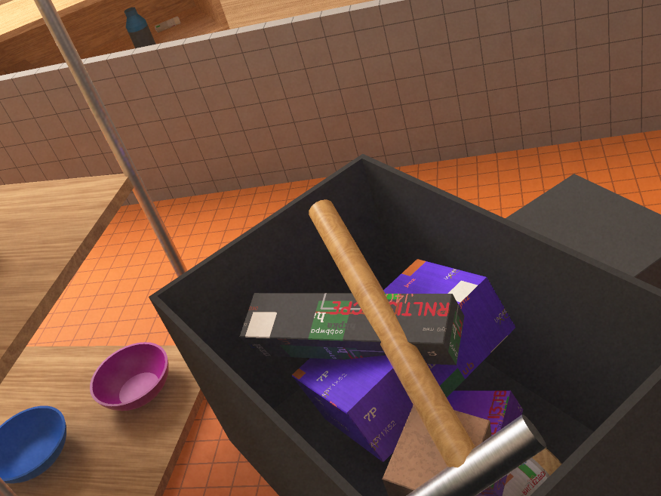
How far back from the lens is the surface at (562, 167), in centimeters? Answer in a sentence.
The camera is 101.8 cm from the surface at (562, 167).
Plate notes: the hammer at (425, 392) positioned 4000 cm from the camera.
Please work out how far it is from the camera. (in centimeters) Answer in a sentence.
That 4000 cm doesn't fit this picture. I'd estimate 55.6 cm.
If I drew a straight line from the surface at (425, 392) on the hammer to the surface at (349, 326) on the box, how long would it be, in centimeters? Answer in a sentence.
It's about 9.3 cm.
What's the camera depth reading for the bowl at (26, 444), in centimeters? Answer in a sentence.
I'd estimate 85.1 cm.
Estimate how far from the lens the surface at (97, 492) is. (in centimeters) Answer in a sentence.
The depth is 77.7 cm.
